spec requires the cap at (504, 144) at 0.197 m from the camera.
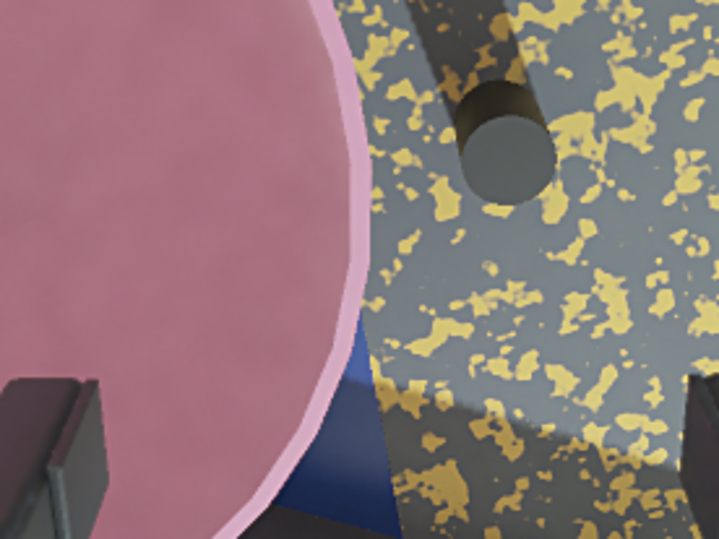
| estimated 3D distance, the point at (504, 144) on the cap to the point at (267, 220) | 0.046 m. |
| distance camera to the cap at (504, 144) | 0.231 m. |
